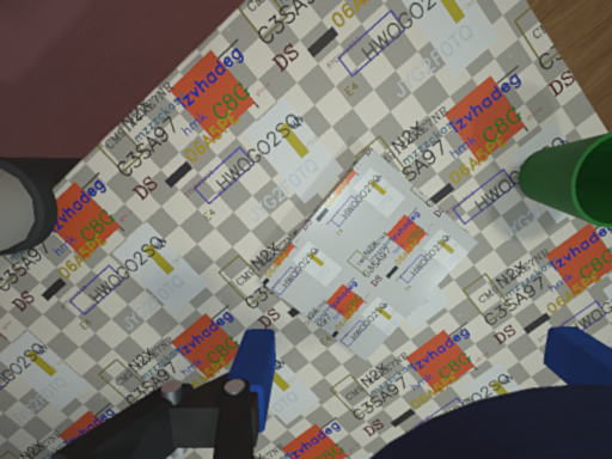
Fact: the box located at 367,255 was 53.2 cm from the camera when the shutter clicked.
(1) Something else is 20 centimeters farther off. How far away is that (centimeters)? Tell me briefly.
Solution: Going by the figure you gave, it's 73.2 centimeters.
